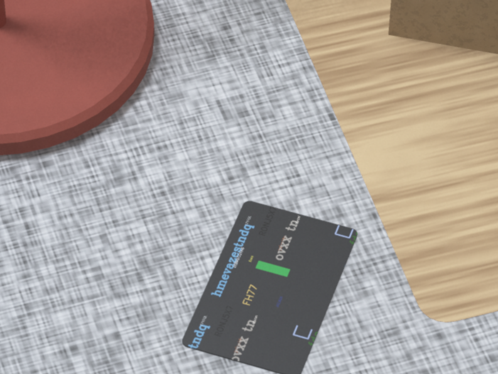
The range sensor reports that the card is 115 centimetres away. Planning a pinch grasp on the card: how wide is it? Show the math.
Depth = 115.0 cm (as stated)
Endpoints: (215, 265), (326, 310)
Size in the image = √((326 − 215)² + (310 − 265)²) = 120 px
Focal length ≈ 2410 px
Actual size = depth × size in the image / focal length = 115.0 × 120 / 2410 = 5.7 cm
